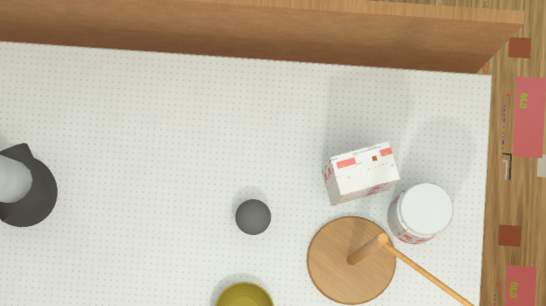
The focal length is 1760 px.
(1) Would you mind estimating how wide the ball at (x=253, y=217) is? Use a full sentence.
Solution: Measured across, the ball at (x=253, y=217) comes to 0.06 m.
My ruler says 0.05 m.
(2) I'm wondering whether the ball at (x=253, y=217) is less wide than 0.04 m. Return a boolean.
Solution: False
